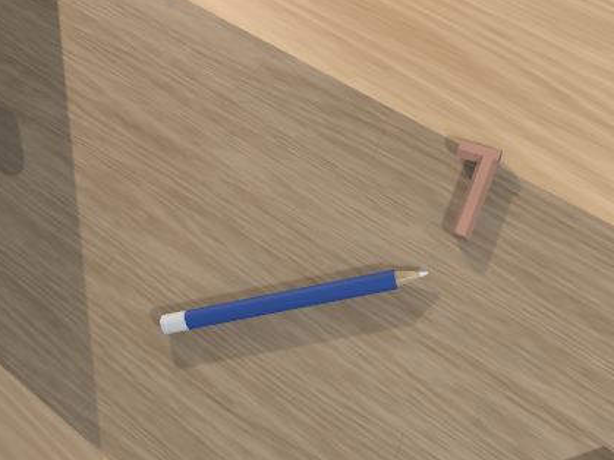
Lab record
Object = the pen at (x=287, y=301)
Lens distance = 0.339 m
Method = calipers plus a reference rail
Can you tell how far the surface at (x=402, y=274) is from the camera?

~0.33 m

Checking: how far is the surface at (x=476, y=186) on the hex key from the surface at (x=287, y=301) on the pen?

~0.113 m

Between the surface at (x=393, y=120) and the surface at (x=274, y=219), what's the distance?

~0.086 m

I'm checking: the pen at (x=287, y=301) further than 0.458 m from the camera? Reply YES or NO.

NO

